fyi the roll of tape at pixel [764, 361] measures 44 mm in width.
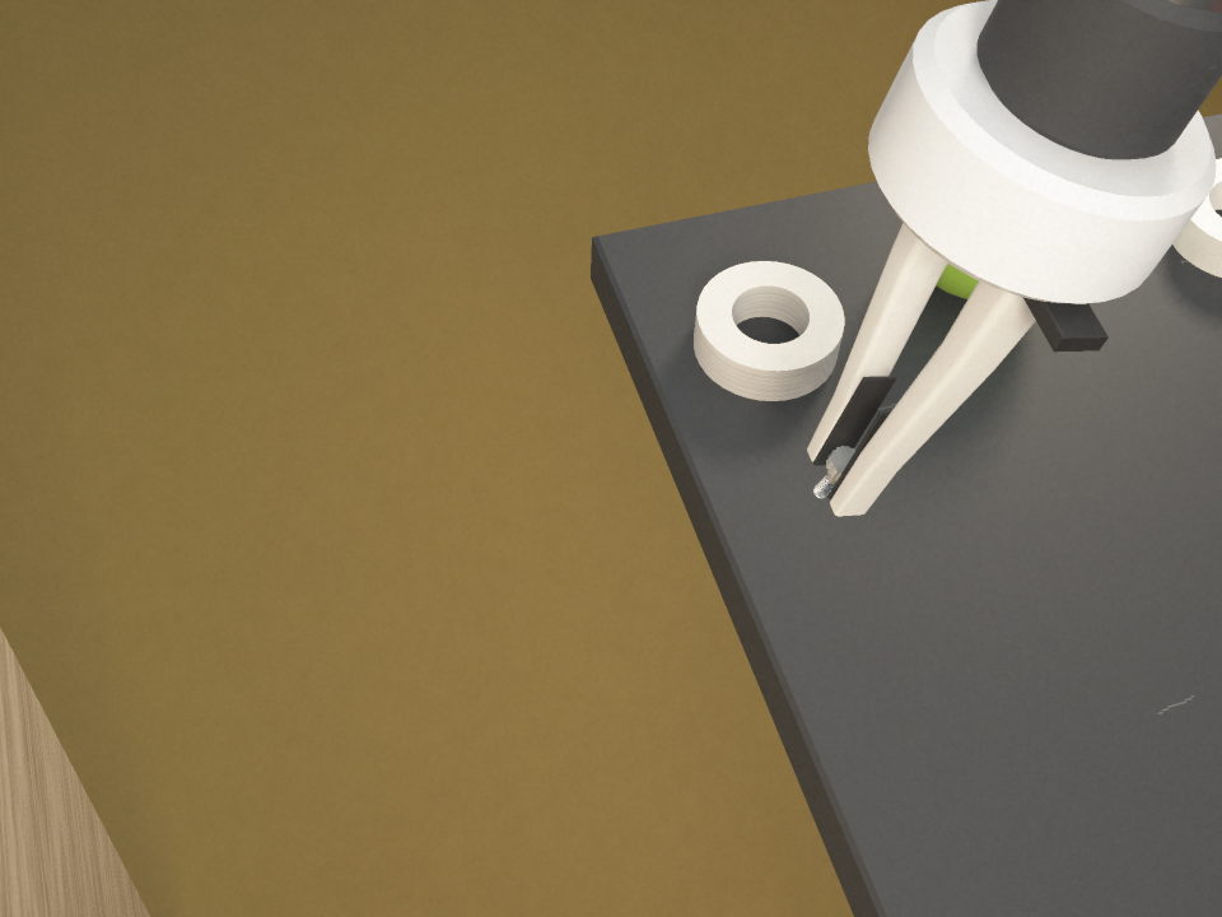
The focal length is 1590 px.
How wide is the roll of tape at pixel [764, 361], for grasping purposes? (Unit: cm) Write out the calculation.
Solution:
Actual size = 4.4 cm (given)
So the width is 4.4 cm.
